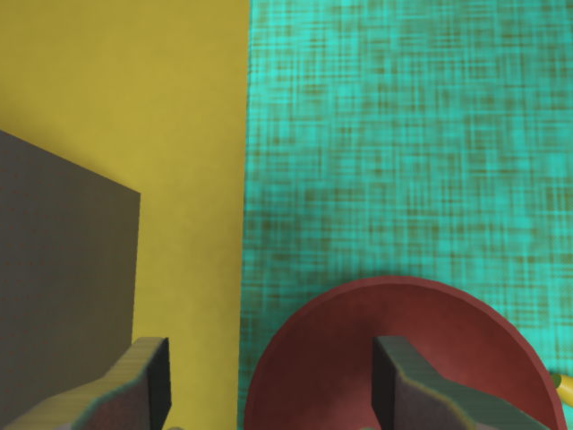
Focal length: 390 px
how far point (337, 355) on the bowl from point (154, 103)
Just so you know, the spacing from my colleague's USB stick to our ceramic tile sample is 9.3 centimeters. 95.4 centimeters.
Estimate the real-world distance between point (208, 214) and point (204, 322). 25.8 centimeters.
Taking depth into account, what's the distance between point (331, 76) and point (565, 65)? 10.5 centimeters.
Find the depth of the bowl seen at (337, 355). 17 centimeters.
